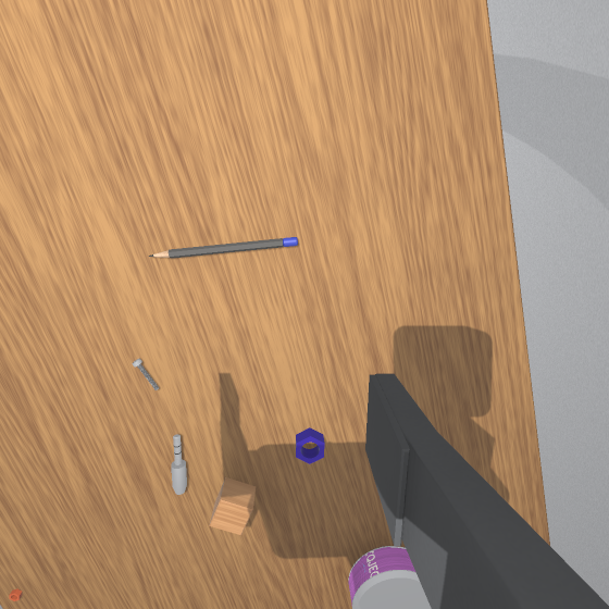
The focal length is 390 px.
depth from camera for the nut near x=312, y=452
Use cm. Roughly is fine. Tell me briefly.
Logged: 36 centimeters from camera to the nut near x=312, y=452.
Depth: 36 centimeters.
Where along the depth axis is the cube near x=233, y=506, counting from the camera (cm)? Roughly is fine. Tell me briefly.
34 centimeters from the camera.
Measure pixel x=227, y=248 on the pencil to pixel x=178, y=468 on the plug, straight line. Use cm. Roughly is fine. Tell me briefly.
It comes to 20 centimeters.
